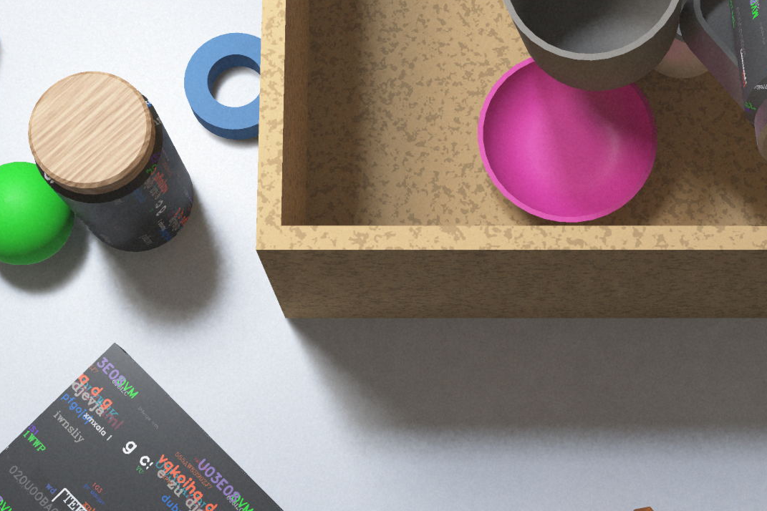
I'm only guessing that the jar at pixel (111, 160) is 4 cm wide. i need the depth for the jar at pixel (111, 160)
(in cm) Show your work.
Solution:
Physical size ~ 6.1 cm
Edges: (66, 203), (159, 118)
Apparent size = sqrt((159 - 66)**2 + (203 - 118)**2) = 126 px
Focal length ~ 1310 px
Depth = focal length * physical size / apparent size = 1310 * 6.1 / 126 = 63.4 cm
